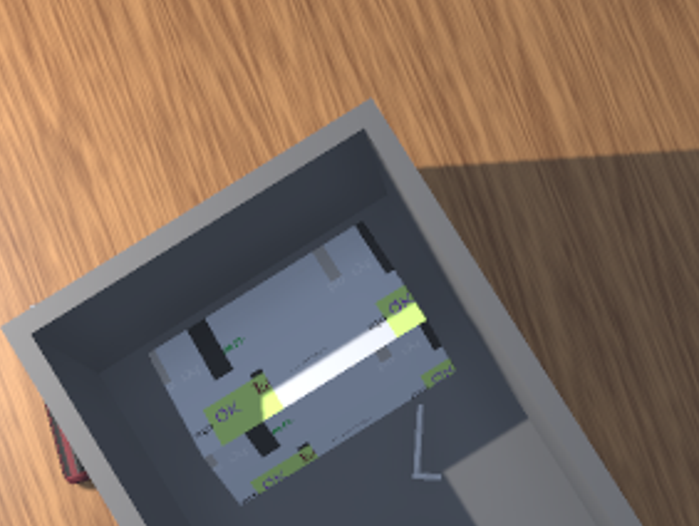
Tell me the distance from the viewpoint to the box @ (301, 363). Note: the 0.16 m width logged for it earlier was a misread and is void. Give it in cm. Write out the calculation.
Actual size ≈ 11.7 cm
Edge pixels: (253, 288), (346, 437)
Size in pixels = √((346 − 253)² + (437 − 288)²) = 176 px
Focal length ≈ 2370 px
Distance from the camera = focal length × actual size / size in pixels = 2370 × 11.7 / 176 = 157.6 cm
